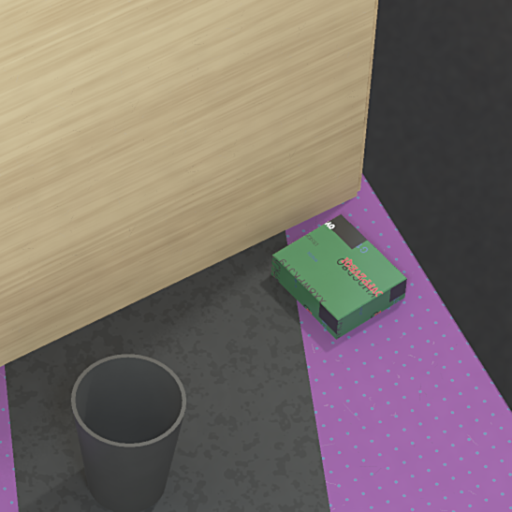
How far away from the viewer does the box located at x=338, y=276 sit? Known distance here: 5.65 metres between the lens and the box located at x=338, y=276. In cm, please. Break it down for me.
Distance ≈ 565.0 cm (your figure)
So the depth is 565.0 cm.
